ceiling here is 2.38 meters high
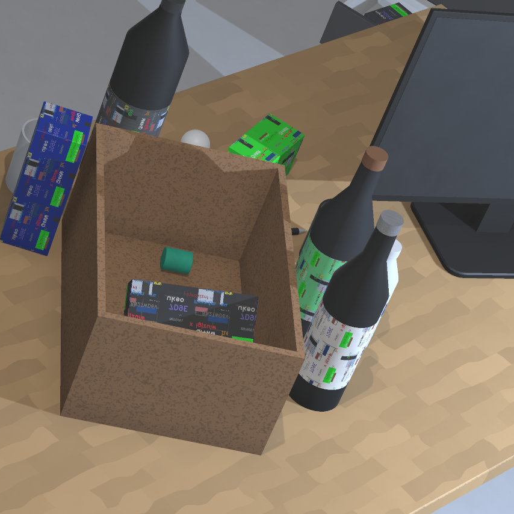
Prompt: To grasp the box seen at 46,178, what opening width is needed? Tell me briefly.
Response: It measures about 0.07 meters.

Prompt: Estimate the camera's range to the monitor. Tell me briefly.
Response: Looks like 3.33 meters.

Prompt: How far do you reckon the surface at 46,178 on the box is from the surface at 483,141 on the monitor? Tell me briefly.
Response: I get 0.65 meters.

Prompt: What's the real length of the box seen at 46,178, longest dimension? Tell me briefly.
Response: Maybe 0.2 meters.

